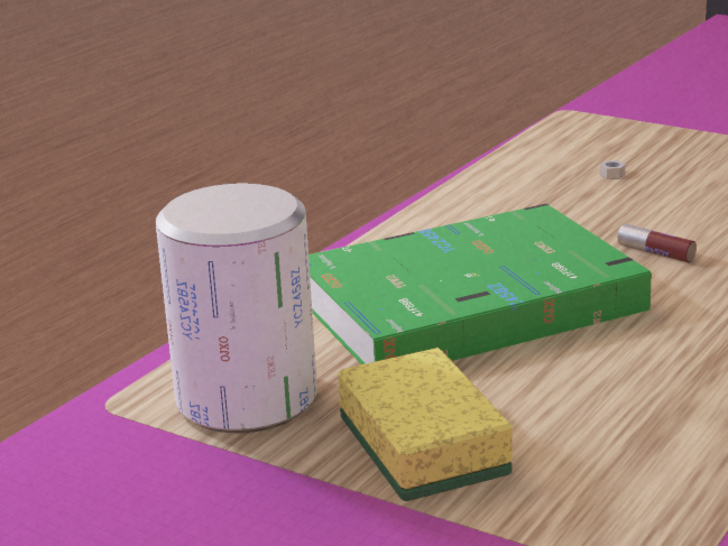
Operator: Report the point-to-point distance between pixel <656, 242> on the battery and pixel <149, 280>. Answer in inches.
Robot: Approximately 75 inches.
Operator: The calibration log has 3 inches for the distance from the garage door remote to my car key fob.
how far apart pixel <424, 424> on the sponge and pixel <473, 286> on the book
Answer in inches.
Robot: Approximately 6 inches.
